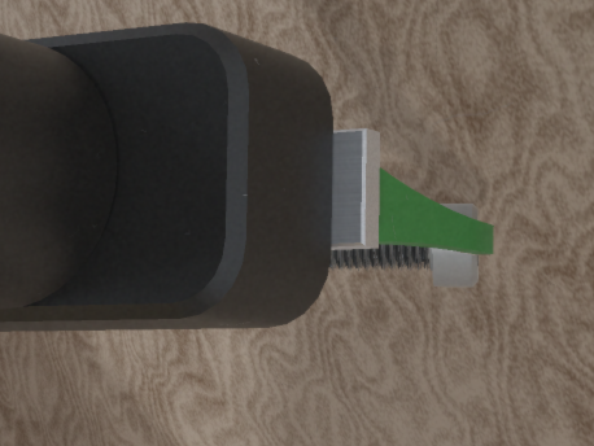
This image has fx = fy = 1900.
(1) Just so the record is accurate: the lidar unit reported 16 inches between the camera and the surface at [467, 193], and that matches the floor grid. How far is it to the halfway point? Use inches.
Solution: 8 inches.
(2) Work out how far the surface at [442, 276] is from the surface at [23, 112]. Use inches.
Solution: About 5 inches.
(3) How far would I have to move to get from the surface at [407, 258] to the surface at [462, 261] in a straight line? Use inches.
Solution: About 0.4 inches.
